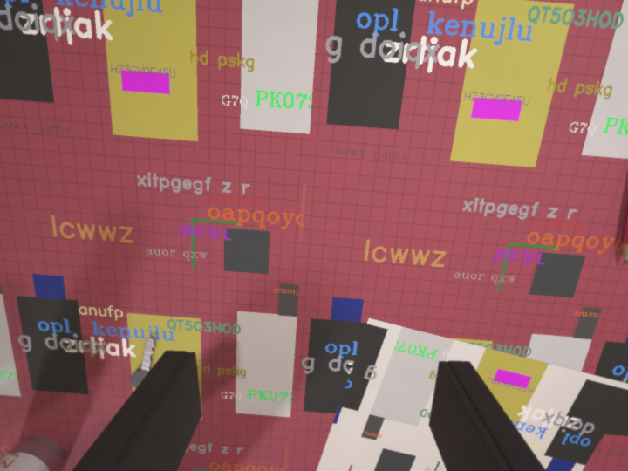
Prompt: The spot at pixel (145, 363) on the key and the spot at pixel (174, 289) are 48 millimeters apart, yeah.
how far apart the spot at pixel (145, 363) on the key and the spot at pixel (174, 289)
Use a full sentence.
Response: In the real scene, the spot at pixel (145, 363) on the key and the spot at pixel (174, 289) are separated by 48 millimeters, point to point.

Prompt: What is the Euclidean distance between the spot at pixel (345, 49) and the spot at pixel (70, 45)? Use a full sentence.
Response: The segment joining the spot at pixel (345, 49) and the spot at pixel (70, 45) has a length of 121 millimeters.

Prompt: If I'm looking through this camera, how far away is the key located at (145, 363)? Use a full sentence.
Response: The distance between the lens and the key located at (145, 363) is 167 millimeters.

